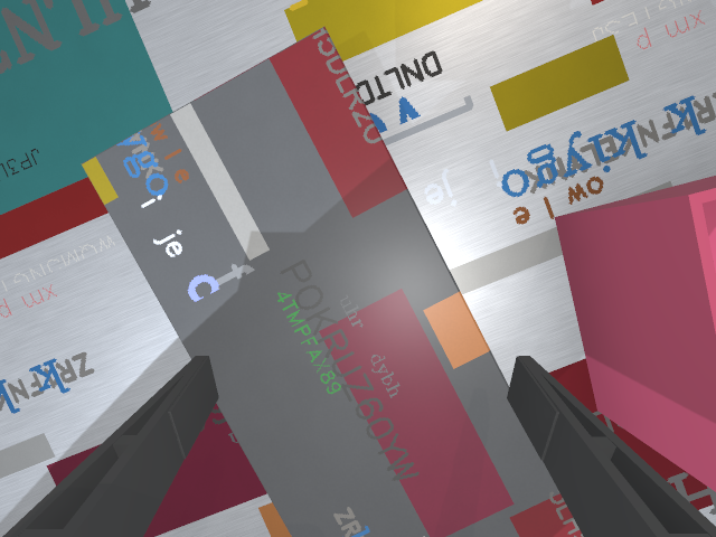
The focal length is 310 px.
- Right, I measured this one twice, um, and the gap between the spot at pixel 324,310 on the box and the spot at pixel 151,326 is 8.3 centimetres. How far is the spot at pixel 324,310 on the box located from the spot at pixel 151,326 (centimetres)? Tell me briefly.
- It's 8.3 centimetres.
